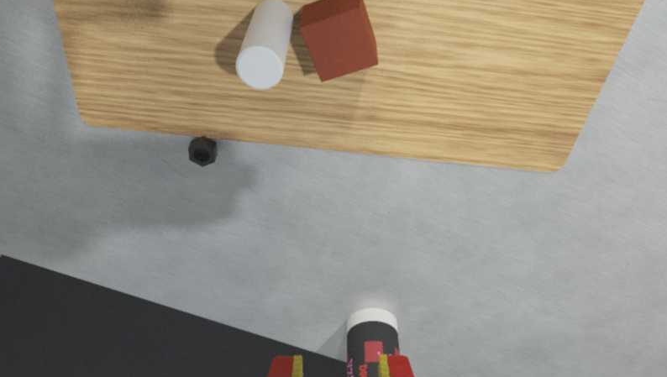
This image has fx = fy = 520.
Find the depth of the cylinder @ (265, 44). 26.8 centimeters
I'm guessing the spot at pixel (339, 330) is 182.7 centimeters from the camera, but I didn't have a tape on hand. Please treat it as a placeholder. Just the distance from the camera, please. 54.1 centimeters
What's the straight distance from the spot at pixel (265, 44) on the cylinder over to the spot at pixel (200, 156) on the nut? 15.1 centimeters
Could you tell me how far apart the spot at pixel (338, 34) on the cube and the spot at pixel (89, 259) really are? 33.1 centimeters
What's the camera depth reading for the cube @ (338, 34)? 29.7 centimeters
